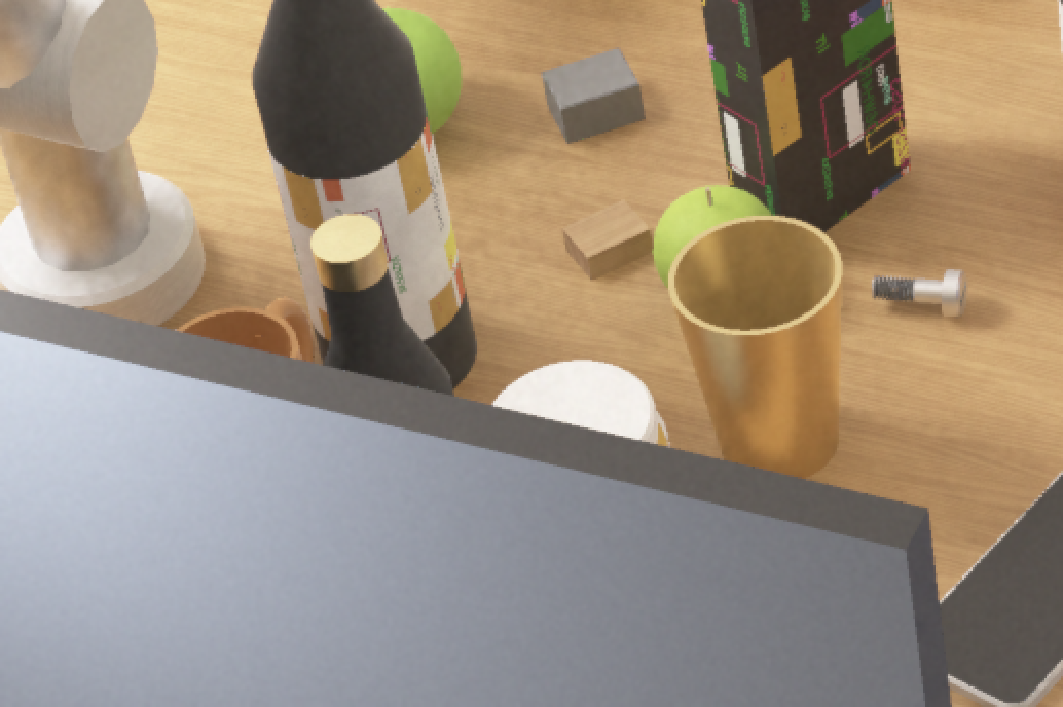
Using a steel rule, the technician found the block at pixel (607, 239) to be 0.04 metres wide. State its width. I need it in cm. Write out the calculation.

Physical span = 4.0 cm (your figure)
Answer: 4.0 cm
